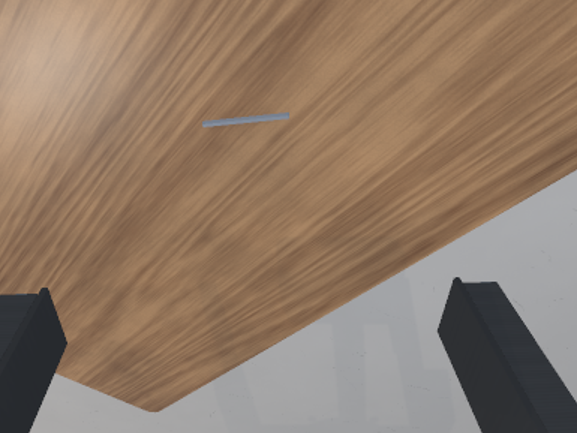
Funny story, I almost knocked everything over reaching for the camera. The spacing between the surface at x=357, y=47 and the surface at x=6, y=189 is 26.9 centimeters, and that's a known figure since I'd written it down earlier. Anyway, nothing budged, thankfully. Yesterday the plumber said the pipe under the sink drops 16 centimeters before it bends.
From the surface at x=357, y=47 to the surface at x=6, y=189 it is 26.9 centimeters.
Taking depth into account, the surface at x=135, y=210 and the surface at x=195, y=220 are 4.5 centimeters apart.
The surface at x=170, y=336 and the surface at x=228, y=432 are 22.5 centimeters apart.
